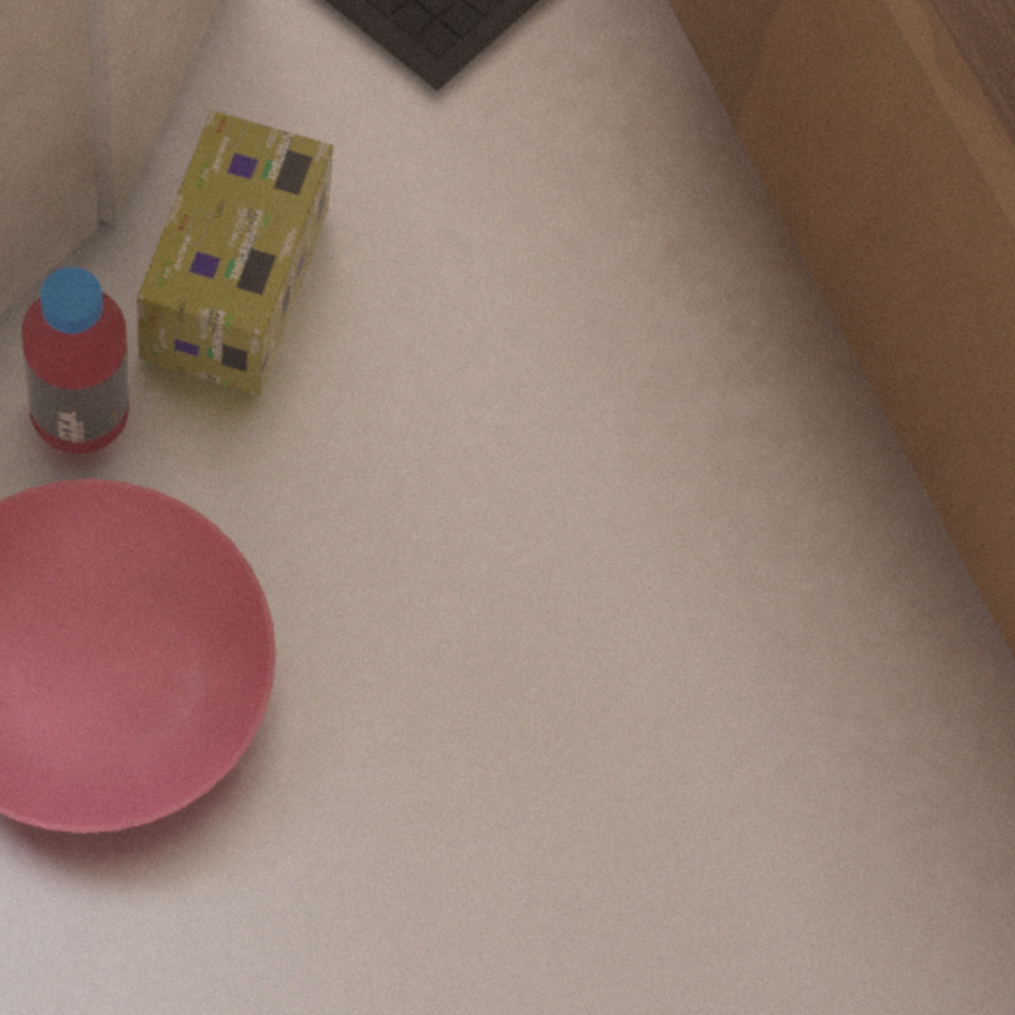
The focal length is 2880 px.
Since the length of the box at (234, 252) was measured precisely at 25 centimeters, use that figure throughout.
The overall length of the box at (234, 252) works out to 25 centimeters.
